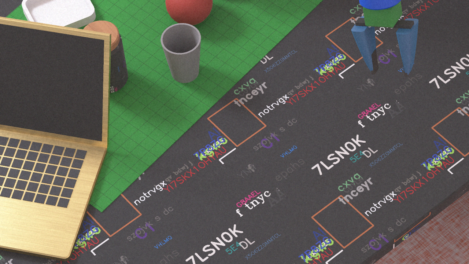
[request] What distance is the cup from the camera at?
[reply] ~2.71 metres.
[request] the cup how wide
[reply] ~0.06 metres.
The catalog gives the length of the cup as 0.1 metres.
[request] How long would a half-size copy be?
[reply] 0.05 metres.
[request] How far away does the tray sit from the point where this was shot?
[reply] ~2.81 metres.
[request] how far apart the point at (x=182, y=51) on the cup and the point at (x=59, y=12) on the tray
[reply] ~0.25 metres.
